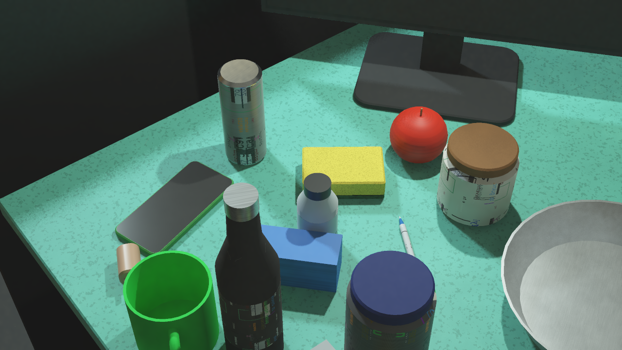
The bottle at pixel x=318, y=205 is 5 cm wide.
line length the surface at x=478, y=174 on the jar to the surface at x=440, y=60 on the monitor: 32 cm
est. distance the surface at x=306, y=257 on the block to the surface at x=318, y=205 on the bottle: 6 cm
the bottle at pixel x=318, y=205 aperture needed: 5 cm
